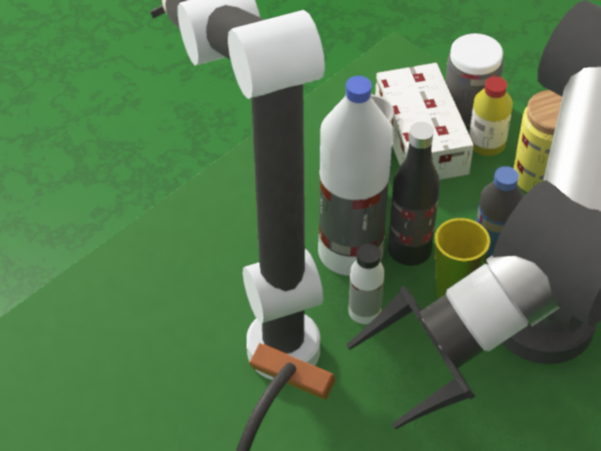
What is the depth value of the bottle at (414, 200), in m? 1.73
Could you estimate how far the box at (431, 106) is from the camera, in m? 1.94
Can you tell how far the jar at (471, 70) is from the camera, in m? 1.91
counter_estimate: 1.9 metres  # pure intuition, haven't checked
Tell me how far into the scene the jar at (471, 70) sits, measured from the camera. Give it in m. 1.91
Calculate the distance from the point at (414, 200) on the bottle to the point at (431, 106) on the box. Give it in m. 0.25
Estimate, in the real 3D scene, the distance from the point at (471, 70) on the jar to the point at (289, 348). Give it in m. 0.5
